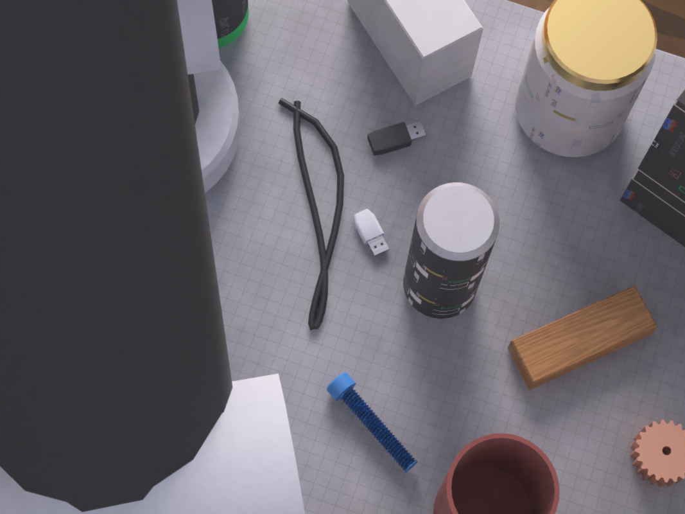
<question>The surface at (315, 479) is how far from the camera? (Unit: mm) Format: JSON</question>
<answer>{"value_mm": 990}</answer>
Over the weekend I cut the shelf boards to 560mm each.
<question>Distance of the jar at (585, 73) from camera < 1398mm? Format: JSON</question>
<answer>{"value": true}</answer>
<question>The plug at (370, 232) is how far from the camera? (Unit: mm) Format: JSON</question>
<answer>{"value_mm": 1042}</answer>
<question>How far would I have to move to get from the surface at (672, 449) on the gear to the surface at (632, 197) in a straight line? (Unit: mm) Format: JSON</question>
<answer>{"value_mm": 185}</answer>
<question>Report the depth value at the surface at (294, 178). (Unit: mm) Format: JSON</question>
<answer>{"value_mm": 1063}</answer>
